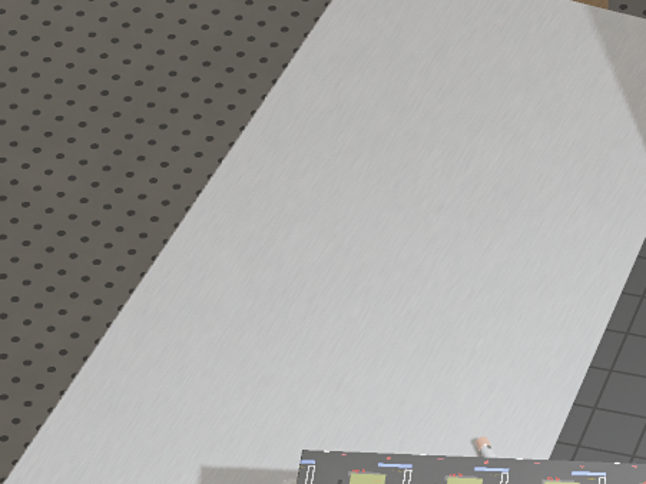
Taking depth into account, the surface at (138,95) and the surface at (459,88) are 3.5 feet apart.
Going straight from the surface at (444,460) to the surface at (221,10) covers 4.9 feet.
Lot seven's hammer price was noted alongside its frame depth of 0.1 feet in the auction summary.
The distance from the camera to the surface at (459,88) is 14.1 feet.
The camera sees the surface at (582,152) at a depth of 13.9 feet.
